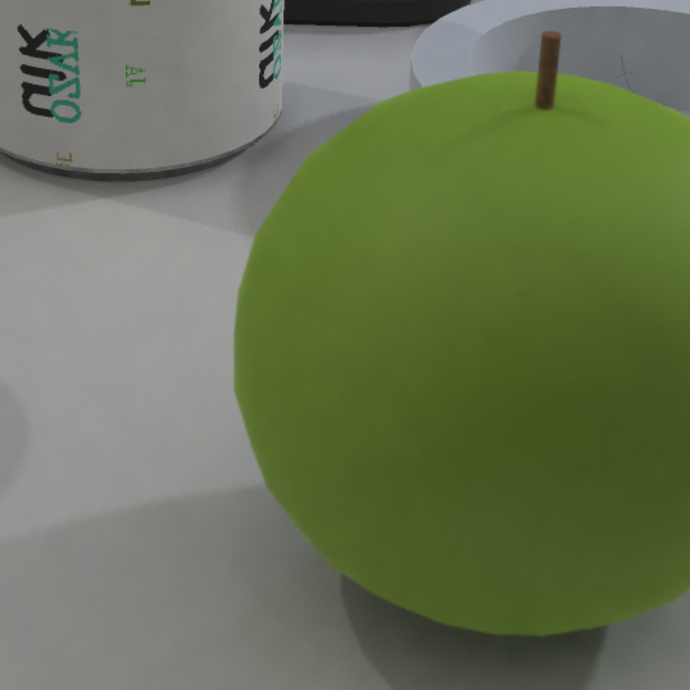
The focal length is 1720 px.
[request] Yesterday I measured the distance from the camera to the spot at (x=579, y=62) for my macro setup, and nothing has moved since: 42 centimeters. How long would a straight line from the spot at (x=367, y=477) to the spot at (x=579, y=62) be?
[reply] 22 centimeters.
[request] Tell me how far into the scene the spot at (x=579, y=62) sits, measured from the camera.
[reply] 42 centimeters.
